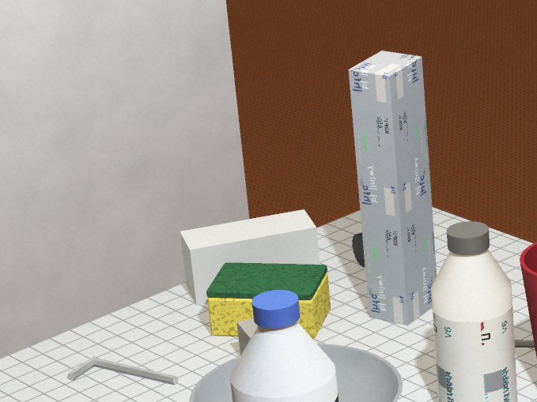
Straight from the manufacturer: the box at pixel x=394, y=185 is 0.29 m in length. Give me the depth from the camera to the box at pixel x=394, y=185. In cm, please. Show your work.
Real span = 29.0 cm (your figure)
Edge pixels: (384, 51), (403, 324)
Span in the image = √((403 − 384)² + (324 − 51)²) = 274 px
Focal length ≈ 2300 px
Distance = focal length × real span / span in the image = 2300 × 29.0 / 274 = 243.4 cm
